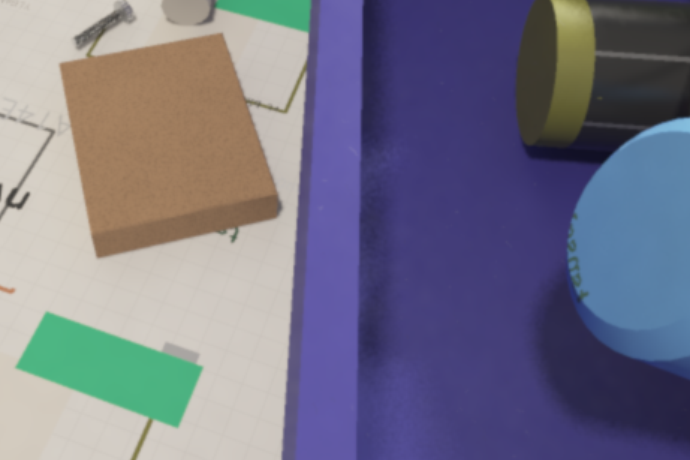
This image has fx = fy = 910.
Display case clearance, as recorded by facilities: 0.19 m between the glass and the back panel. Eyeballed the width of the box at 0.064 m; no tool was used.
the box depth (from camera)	0.397 m
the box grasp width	0.079 m
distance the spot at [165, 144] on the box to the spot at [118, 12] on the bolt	0.099 m
